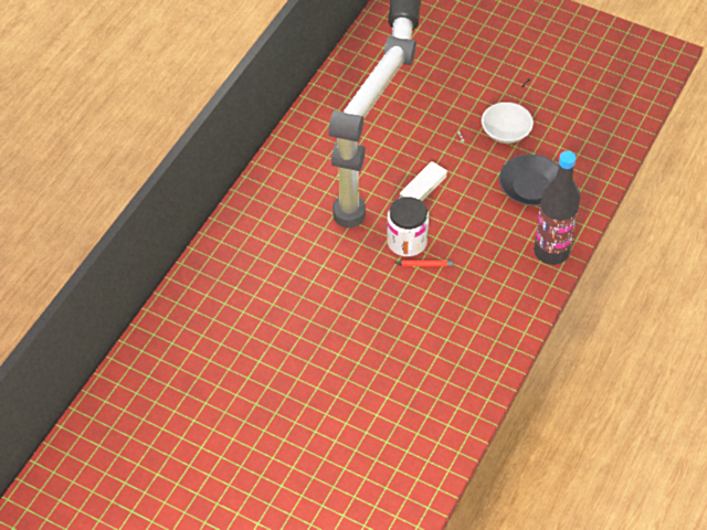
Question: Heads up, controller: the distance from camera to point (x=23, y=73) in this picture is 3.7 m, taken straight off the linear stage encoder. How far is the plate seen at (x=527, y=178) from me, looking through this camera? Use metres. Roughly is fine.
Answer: 2.6

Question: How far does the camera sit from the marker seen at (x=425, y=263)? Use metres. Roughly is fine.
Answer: 2.5

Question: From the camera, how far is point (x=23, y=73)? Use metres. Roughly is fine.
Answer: 3.7

